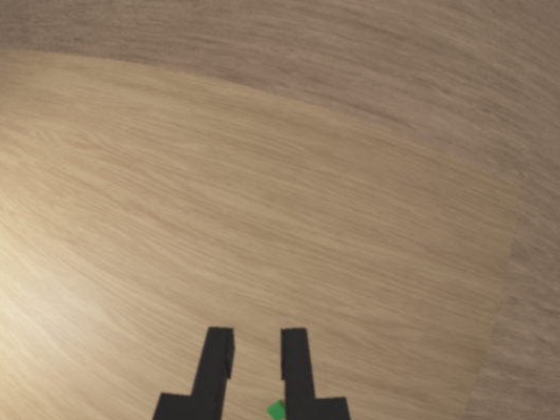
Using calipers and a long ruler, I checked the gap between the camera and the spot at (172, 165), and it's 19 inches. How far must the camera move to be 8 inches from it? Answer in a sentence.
That comes to 11 inches.
